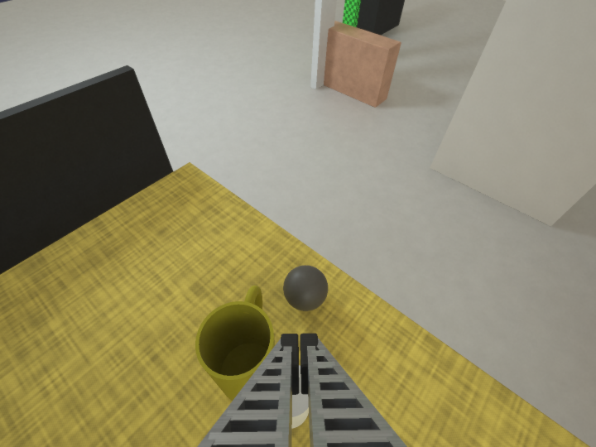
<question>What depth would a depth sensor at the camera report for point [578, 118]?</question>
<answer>44.1 inches</answer>
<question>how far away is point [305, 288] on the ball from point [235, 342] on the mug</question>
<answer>3.9 inches</answer>
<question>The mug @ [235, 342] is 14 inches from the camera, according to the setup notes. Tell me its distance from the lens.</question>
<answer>14 inches</answer>
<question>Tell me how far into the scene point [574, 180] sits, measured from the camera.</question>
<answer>49.3 inches</answer>
